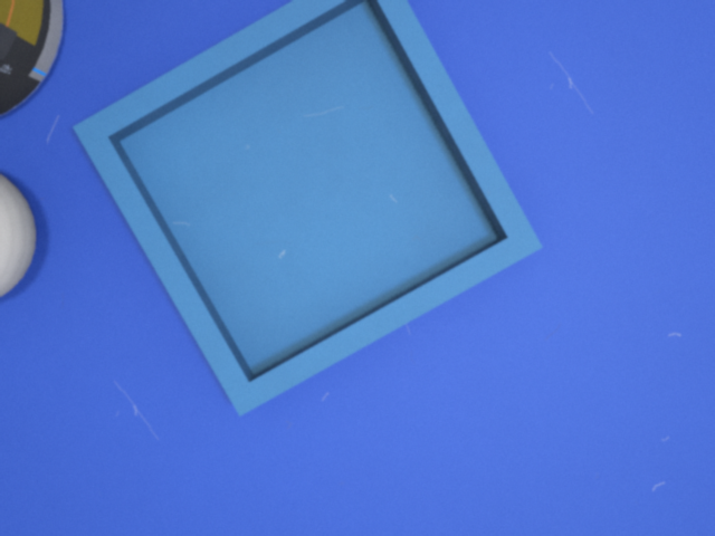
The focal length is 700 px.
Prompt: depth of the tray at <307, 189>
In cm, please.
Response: 21.2 cm

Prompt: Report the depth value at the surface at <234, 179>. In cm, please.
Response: 21.2 cm

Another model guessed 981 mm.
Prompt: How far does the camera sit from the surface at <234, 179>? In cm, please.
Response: 21.2 cm

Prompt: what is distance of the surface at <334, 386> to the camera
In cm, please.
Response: 21.8 cm

